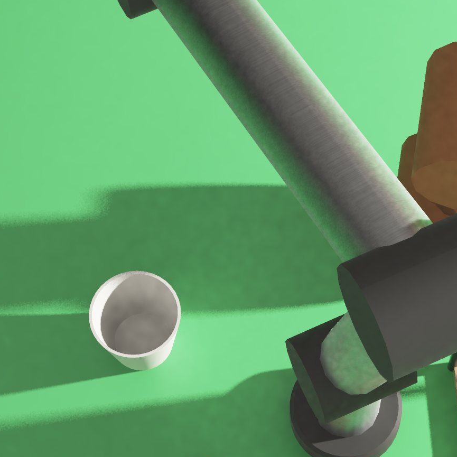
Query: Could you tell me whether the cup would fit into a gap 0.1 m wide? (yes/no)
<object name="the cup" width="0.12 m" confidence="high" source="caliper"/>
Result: No.
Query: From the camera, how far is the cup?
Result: About 2.11 m.
